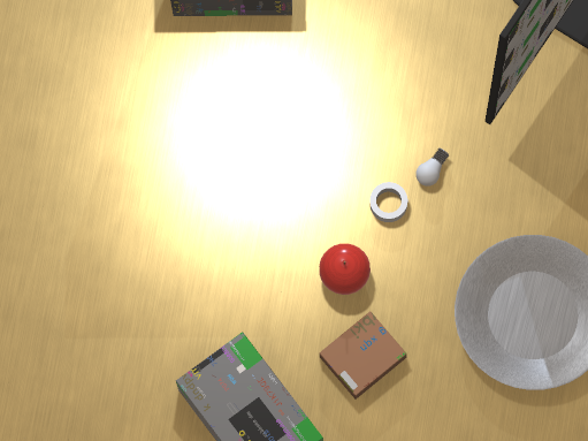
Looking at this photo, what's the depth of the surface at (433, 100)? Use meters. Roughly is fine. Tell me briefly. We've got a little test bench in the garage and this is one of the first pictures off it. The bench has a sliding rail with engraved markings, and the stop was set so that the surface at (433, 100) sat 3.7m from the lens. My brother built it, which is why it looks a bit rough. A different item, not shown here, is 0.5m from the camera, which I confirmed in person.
According to the information above, 3.7m.

